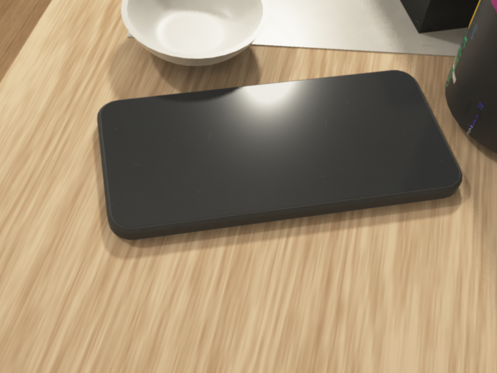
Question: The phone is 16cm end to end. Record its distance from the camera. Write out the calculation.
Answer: Real size ≈ 16.0 cm (given)
Opposite edges: (102, 172), (441, 130)
Size in pixels = √((441 − 102)² + (172 − 130)²) = 342 px
Focal length ≈ 680 px
Distance = focal length × real size / size in pixels = 680 × 16.0 / 342 = 31.8 cm
